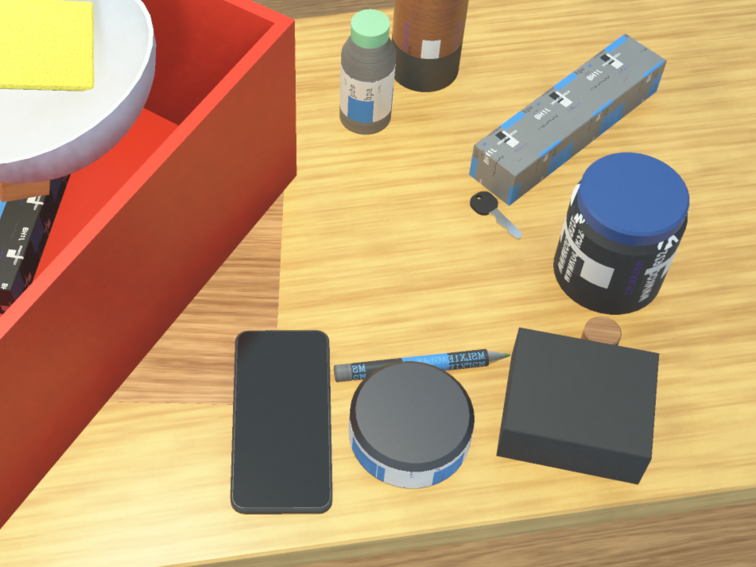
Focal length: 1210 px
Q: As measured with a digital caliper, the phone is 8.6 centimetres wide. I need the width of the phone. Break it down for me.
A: Physical size: about 8.6 cm (from the question)
Answer: 8.6 cm
